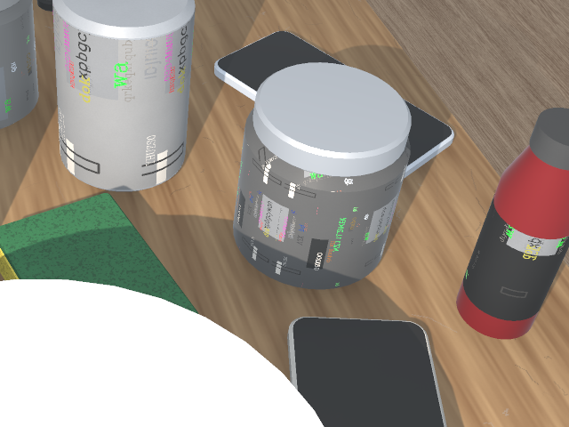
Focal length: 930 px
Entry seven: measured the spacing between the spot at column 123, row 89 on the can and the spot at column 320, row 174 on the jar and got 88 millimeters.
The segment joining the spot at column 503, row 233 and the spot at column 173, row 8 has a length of 152 millimeters.
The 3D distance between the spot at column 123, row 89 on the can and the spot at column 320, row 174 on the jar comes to 88 millimeters.
